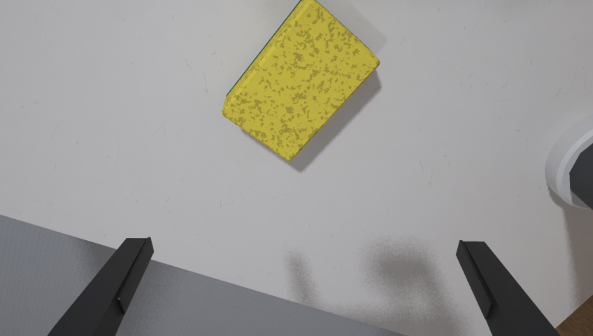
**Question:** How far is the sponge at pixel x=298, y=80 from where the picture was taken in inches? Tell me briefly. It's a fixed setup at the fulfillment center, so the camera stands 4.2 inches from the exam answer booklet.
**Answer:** Roughly 10.9 inches.

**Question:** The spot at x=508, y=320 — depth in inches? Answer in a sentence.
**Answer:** The spot at x=508, y=320 sits about 4.2 inches away.

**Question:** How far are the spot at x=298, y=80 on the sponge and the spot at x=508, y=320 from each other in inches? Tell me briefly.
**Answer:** Straight line: 8 inches.

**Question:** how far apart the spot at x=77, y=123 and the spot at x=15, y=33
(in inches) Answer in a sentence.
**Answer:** It comes to 2.9 inches.

